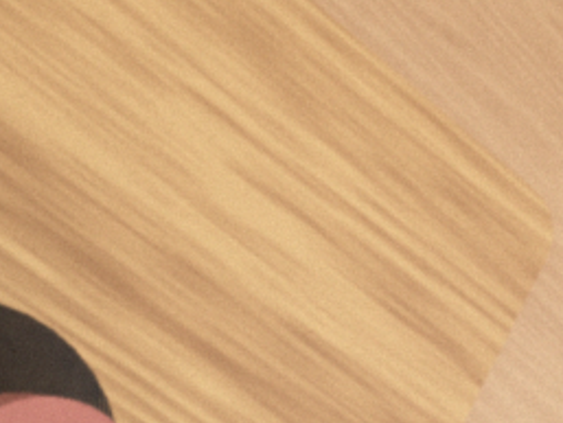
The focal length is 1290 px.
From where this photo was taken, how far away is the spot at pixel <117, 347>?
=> 33.1 centimetres.
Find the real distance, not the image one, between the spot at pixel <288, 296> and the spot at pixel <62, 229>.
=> 6.8 centimetres.
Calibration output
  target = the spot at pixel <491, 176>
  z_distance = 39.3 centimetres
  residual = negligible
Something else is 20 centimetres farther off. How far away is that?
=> 59.3 centimetres.
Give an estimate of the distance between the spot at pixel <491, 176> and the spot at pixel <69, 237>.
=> 13.6 centimetres.
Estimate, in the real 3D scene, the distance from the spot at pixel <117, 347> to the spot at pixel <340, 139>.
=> 9 centimetres.
